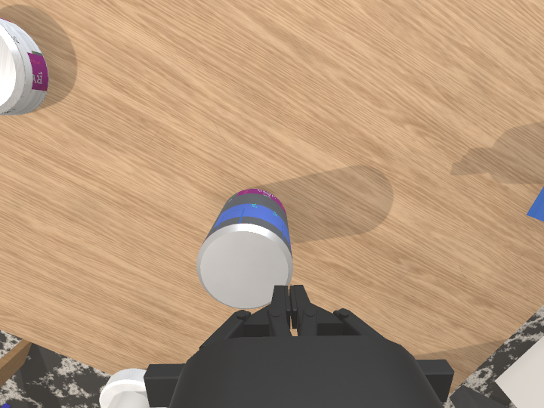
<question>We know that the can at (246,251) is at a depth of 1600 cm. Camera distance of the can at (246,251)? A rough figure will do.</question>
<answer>It looks closer to 20 cm, so I'd double-check that 1600 cm.</answer>
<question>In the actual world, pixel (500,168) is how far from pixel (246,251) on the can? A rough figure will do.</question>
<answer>They're about 29 cm apart.</answer>
